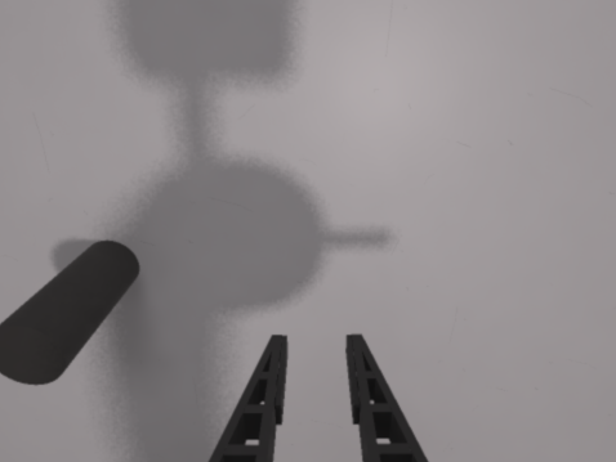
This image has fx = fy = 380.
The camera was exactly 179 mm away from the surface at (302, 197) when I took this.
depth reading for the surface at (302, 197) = 179 mm
